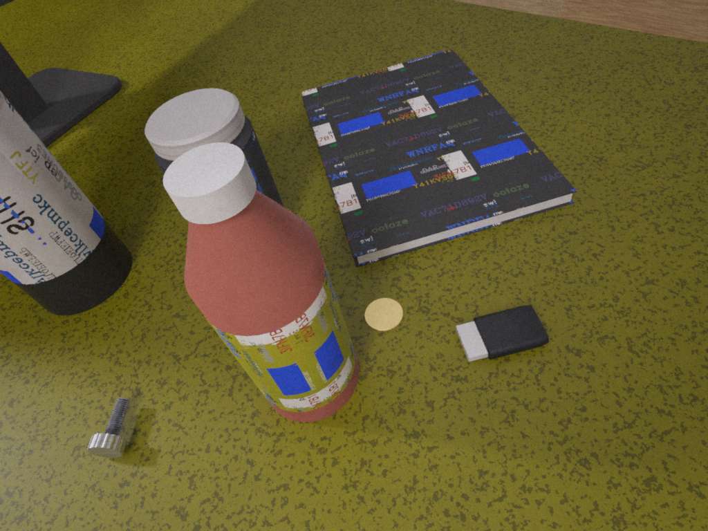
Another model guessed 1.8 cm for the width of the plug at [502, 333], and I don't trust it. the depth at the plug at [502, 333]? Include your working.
Physical span ~ 2.7 cm
Opposite edges: (496, 312), (507, 354)
Span in the image = sqrt((507 - 496)**2 + (354 - 312)**2) = 43 px
Focal length ~ 470 px
Depth = focal length * physical span / span in the image = 470 * 2.7 / 43 = 29.5 cm
